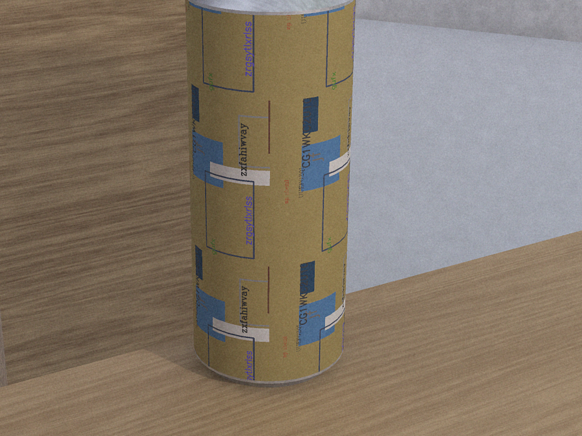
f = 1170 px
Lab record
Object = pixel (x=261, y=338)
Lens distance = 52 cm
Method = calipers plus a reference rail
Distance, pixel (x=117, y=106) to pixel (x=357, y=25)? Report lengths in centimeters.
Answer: approximately 308.6 cm
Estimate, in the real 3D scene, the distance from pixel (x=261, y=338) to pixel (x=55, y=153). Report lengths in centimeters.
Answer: approximately 155.3 cm
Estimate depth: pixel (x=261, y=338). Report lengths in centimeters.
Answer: 52 cm
